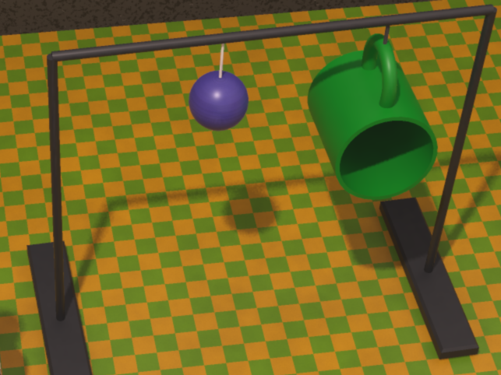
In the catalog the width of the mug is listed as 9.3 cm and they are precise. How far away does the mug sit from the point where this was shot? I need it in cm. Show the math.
Real size ~ 9.3 cm, as given
Edge pixels: (324, 144), (417, 99)
Size in pixels = sqrt((417 - 324)**2 + (144 - 99)**2) = 103 px
Focal length ~ 1530 px
Distance from the camera = focal length * real size / size in pixels = 1530 * 9.3 / 103 = 138.1 cm
